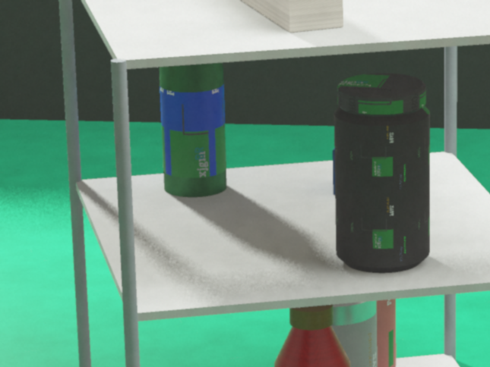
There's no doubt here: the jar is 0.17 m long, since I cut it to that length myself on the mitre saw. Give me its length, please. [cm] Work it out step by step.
Physical size = 17.0 cm (from the question)
So the length is 17.0 cm.
